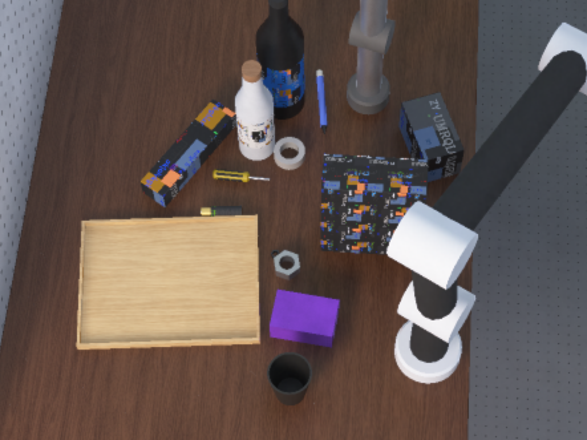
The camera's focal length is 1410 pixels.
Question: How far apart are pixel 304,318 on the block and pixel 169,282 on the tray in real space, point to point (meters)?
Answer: 0.23 m

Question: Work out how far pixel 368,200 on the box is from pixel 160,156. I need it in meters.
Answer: 0.42 m

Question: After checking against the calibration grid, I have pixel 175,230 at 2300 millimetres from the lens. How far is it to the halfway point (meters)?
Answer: 1.15 m

